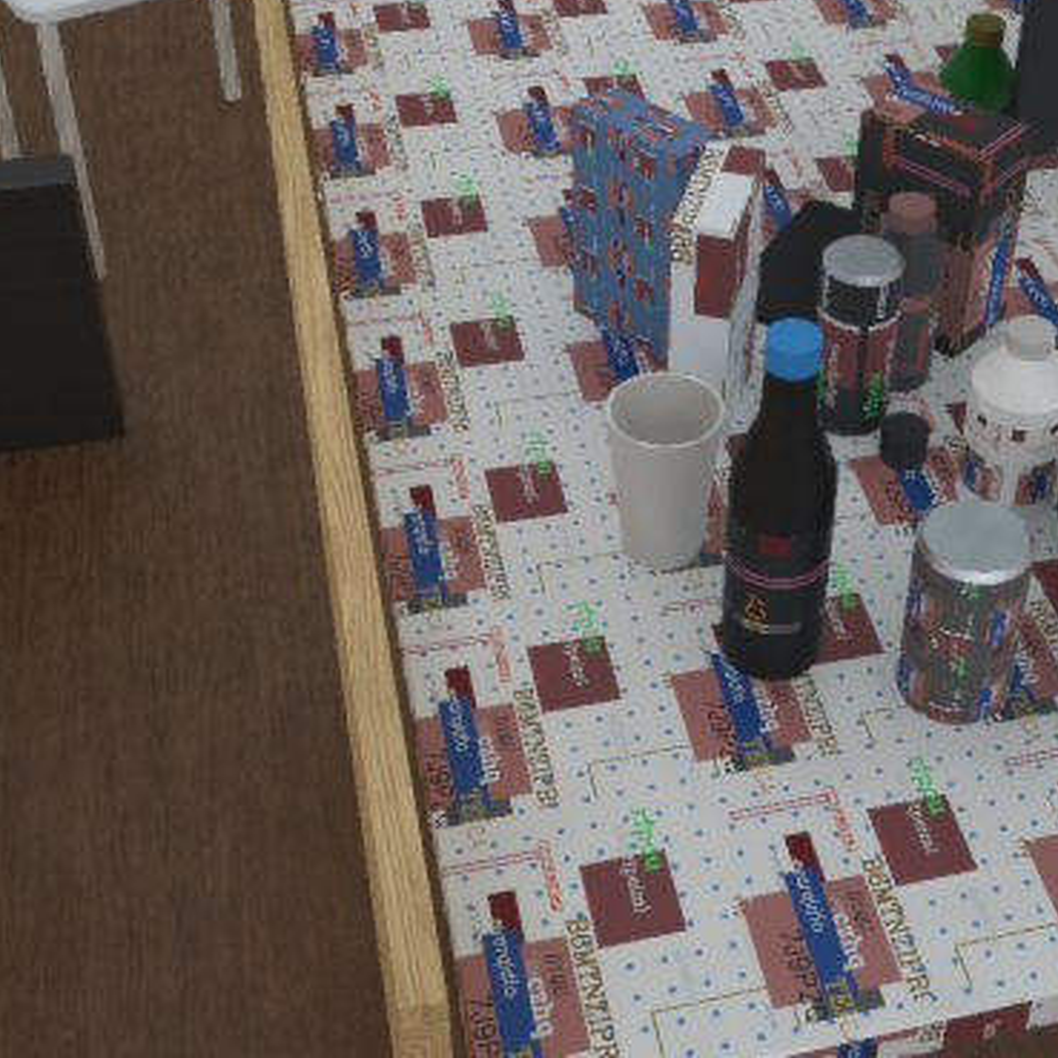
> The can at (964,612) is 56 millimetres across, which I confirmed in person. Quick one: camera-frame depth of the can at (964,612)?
about 898 millimetres
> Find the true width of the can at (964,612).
56 millimetres
